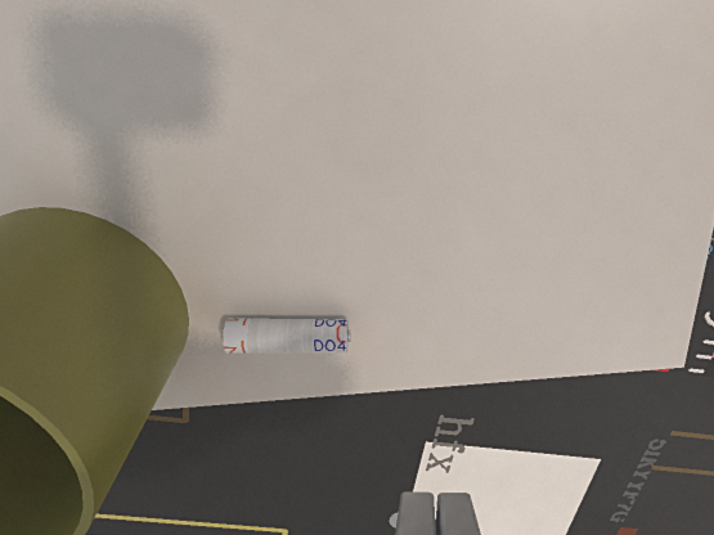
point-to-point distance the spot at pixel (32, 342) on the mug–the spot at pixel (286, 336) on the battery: 9 centimetres
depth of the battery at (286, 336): 22 centimetres
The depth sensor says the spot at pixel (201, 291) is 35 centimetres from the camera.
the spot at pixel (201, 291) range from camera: 35 centimetres
